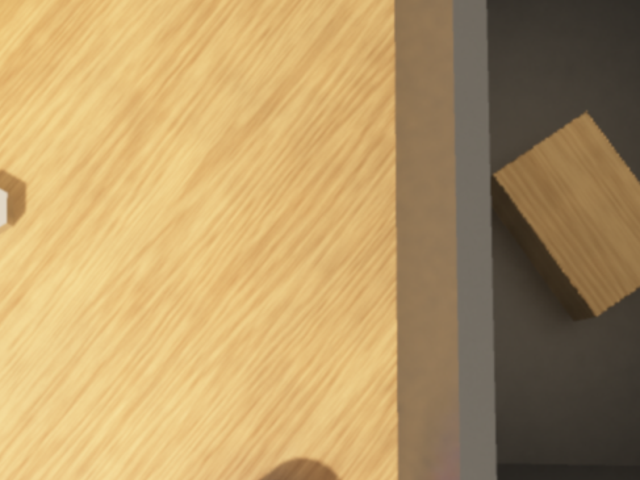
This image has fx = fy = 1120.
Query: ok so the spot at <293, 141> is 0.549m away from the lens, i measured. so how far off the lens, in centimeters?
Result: 54.9 cm from the camera.
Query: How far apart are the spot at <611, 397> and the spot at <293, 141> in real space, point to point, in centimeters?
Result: It comes to 19.2 cm.
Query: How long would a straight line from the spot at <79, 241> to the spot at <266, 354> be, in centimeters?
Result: It comes to 10.6 cm.
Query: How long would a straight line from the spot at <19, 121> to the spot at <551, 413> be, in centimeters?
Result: 29.3 cm
